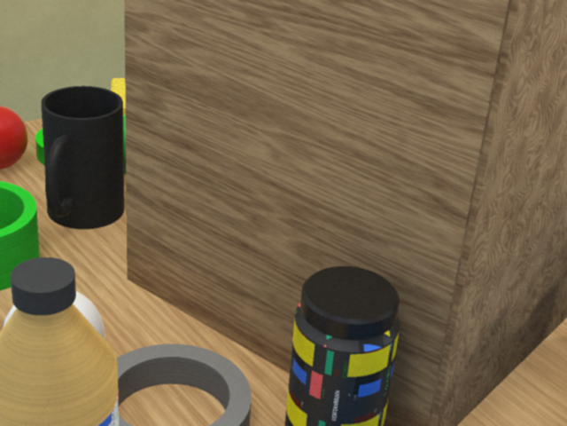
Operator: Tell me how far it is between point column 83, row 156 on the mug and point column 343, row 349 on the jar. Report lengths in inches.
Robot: 13.4
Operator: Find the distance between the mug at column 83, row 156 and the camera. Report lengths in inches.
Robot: 32.4
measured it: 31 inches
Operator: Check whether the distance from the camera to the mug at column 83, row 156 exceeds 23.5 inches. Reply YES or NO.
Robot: YES
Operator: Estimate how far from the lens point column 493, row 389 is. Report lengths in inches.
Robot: 26.9
